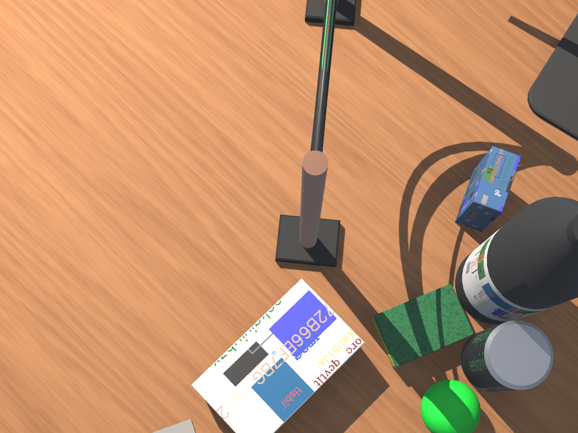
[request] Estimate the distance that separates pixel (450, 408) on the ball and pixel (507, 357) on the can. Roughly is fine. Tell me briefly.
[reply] The 3D distance between pixel (450, 408) on the ball and pixel (507, 357) on the can comes to 9cm.
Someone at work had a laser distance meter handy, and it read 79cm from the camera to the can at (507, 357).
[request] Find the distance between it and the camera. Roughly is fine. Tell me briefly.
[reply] The camera is separated from the can at (507, 357) by 79cm.
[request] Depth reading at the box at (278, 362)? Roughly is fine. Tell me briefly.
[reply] The distance from the camera to the box at (278, 362) is 85cm.
